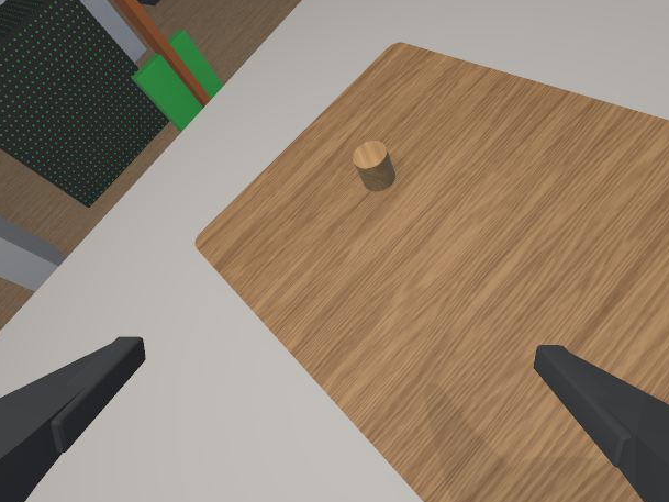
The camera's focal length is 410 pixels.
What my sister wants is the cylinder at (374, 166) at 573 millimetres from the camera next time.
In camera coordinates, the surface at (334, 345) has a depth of 301 millimetres.
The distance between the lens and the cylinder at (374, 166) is 328 millimetres.
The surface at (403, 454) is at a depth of 251 millimetres.
